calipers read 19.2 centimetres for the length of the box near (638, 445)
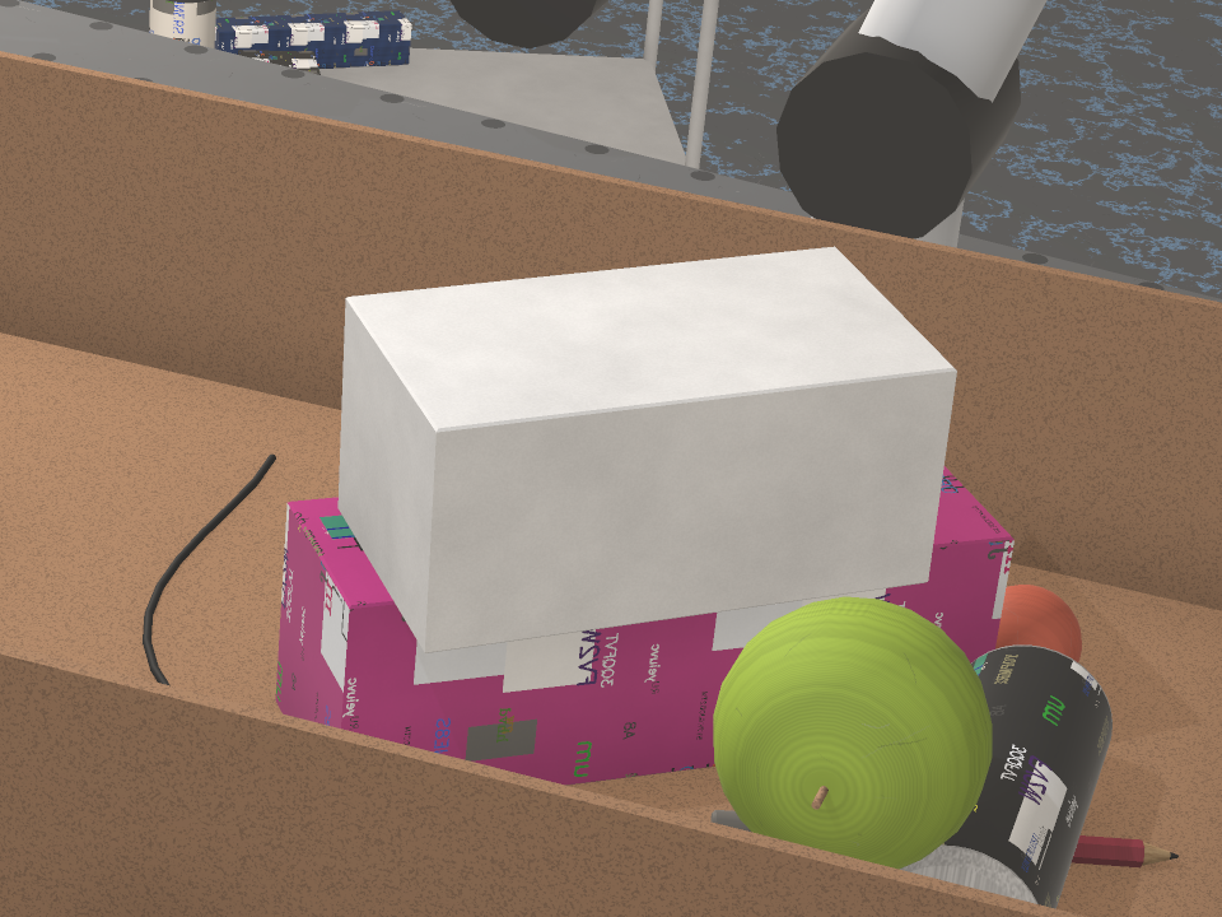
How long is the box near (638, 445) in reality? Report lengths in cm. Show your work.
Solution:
True span ≈ 19.2 cm (given)
There's nothing to calculate: the length is 19.2 cm.
